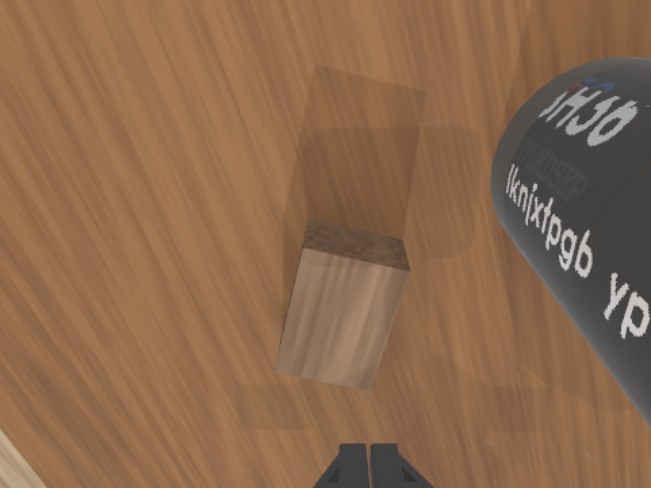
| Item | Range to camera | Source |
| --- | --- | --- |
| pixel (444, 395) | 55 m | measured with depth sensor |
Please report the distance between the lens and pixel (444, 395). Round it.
About 0.19 m, going by the photo. Is 55 m a typo?
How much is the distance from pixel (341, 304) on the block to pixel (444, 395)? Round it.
roughly 0.07 m
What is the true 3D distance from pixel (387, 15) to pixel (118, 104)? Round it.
0.08 m
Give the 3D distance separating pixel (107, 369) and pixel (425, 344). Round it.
About 0.12 m, straight-line.
